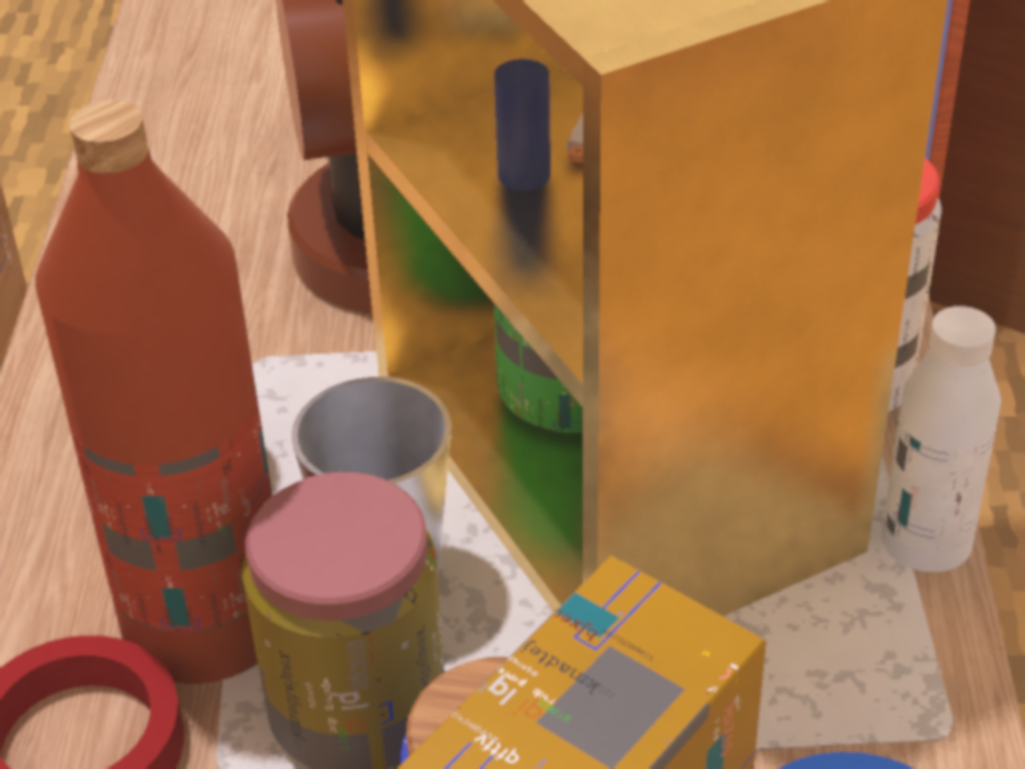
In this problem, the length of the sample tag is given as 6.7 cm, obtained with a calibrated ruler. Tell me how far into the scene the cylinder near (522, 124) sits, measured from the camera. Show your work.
Real span ≈ 6.5 cm
Opposite edges: (520, 59), (525, 189)
Span in pixels = √((525 - 520)² + (189 - 59)²) = 130 px
Focal length ≈ 1920 px
Depth = focal length × real span / span in pixels = 1920 × 6.5 / 130 = 96.0 cm
